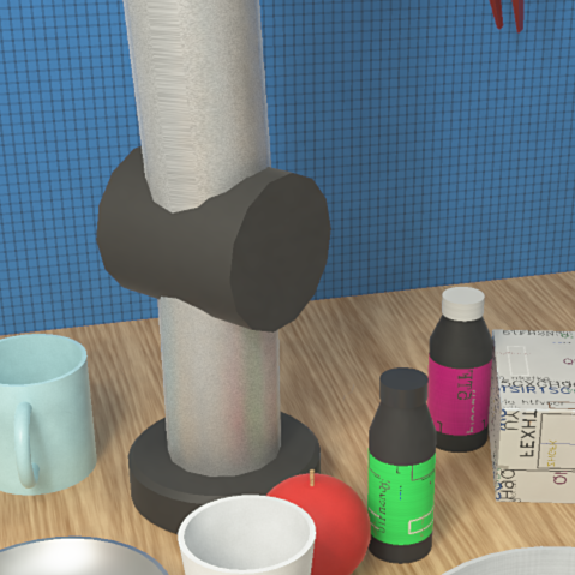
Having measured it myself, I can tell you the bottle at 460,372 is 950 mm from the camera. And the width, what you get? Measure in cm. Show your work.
Distance = 95.0 cm (given)
Edge pixels: (429, 368), (491, 371)
Size in pixels = sqrt((491 - 429)^2 + (371 - 368)^2) = 62 px
Focal length ≈ 1320 px
Actual size = distance * size in pixels / focal length = 95.0 * 62 / 1320 = 4.5 cm
